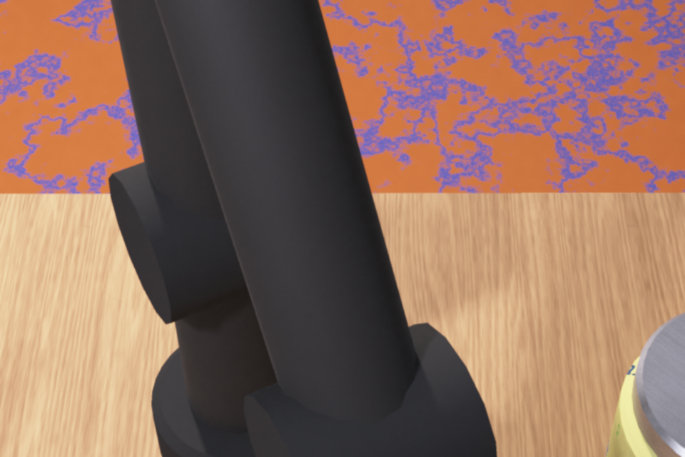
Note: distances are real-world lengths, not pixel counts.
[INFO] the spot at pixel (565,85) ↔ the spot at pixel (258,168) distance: 1.692 m
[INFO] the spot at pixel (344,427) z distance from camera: 0.413 m
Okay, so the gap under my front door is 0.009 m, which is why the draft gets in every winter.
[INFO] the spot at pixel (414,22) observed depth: 2.124 m
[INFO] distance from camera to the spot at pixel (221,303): 0.496 m
